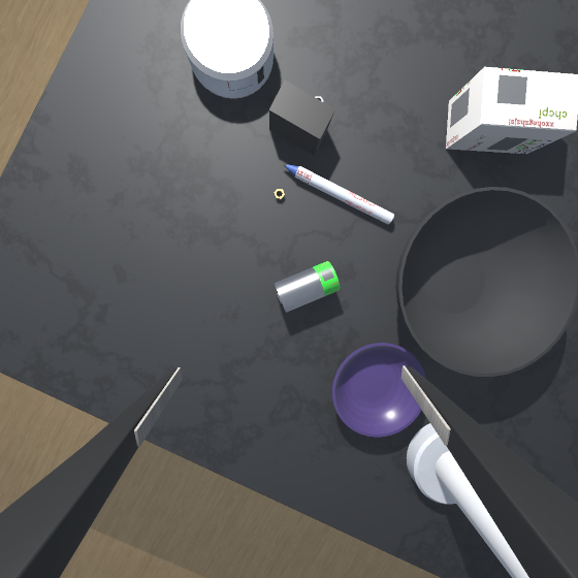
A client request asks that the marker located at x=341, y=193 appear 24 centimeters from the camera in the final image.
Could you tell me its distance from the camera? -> 29.2 centimeters
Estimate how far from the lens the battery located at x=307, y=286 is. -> 27.5 centimeters
